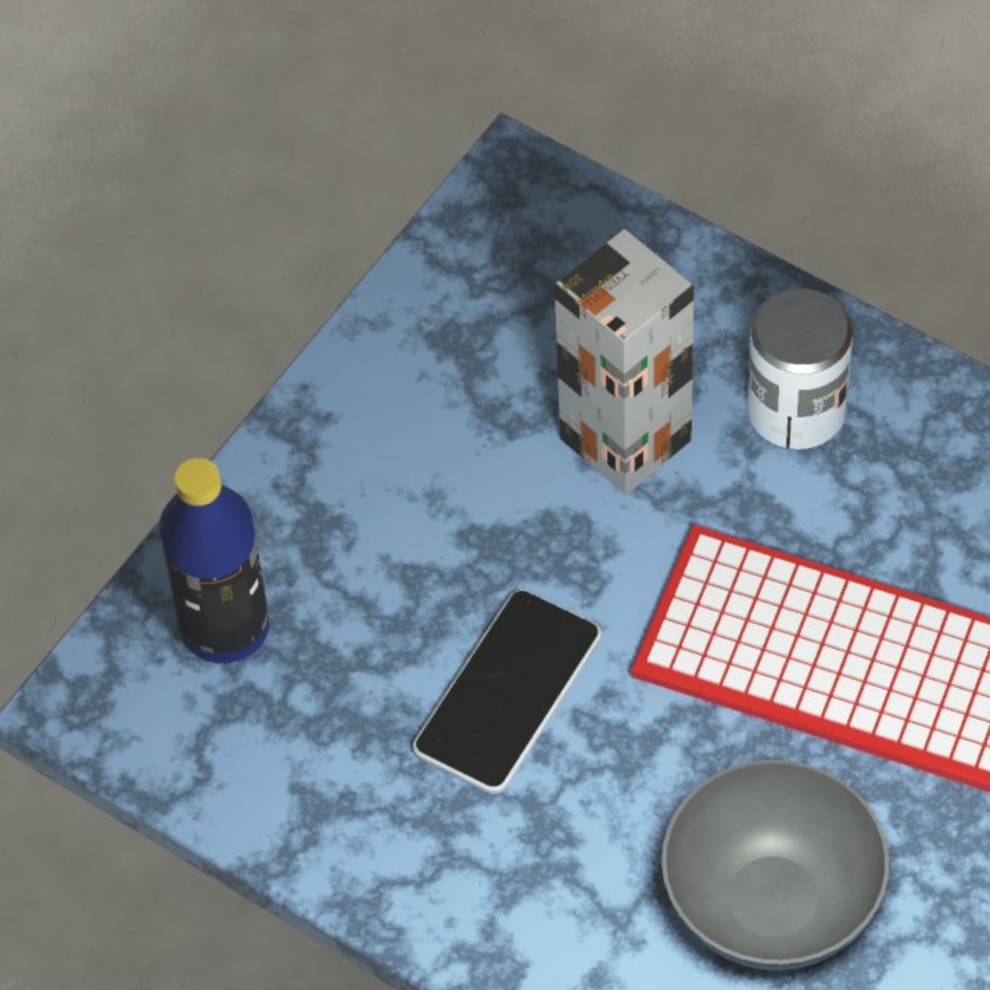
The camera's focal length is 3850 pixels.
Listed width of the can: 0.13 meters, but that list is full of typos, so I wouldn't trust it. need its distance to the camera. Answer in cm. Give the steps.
True size ≈ 7.3 cm
Edge pixels: (748, 366), (849, 371)
Apparent size = √((849 - 748)² + (371 - 366)²) = 101 px
Depth = focal length × true size / apparent size = 3850 × 7.3 / 101 = 278.3 cm
